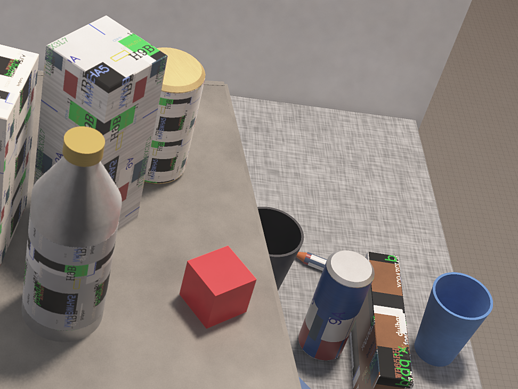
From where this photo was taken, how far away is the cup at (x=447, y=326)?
It's 45.9 inches away.
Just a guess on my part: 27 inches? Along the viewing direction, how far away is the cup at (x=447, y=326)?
About 45.9 inches from the camera.
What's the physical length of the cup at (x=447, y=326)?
Looks like 4.4 inches.
